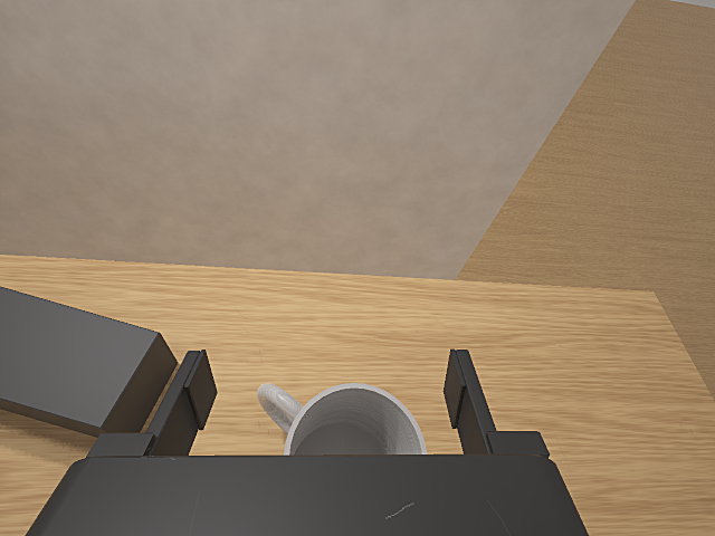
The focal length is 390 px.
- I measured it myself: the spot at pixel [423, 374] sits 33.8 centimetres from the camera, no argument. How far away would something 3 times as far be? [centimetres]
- 101.4 centimetres.
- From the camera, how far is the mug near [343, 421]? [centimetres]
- 29.7 centimetres.
